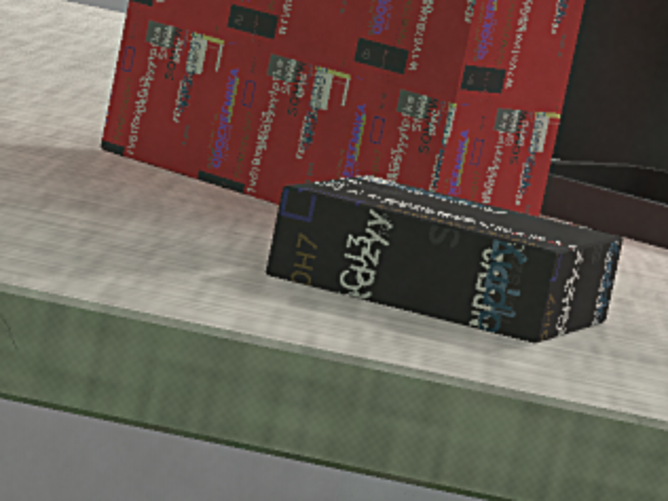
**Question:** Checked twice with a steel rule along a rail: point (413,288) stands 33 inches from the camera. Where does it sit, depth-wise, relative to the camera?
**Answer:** 33 inches.

